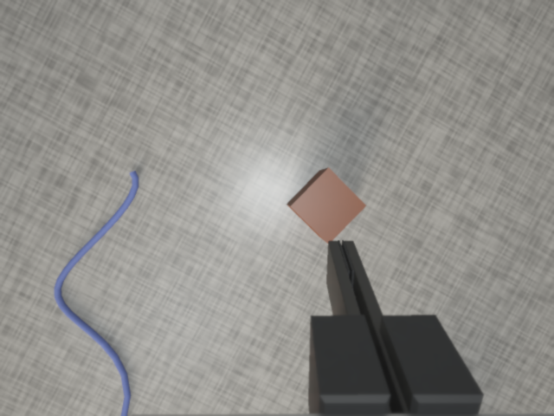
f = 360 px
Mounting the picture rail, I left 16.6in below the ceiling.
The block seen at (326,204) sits 8.3in from the camera.
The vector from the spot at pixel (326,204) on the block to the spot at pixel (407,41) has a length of 5in.
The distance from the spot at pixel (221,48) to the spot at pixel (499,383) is 11.8in.
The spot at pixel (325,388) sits 2.9in from the camera.
